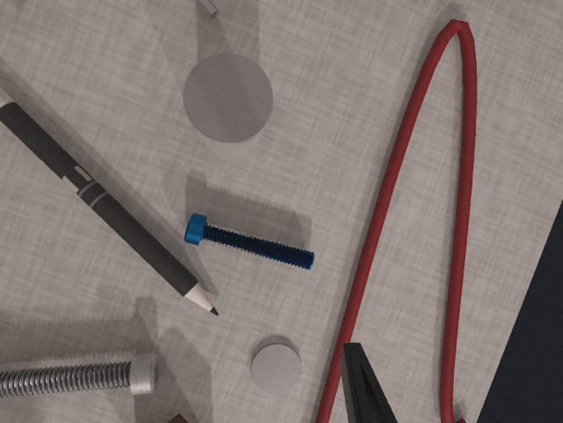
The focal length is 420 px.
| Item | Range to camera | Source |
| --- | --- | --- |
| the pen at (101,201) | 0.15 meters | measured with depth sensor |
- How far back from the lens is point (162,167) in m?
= 0.16
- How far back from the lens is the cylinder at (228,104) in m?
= 0.108
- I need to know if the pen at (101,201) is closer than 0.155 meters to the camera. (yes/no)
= yes
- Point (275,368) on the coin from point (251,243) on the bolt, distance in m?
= 0.052
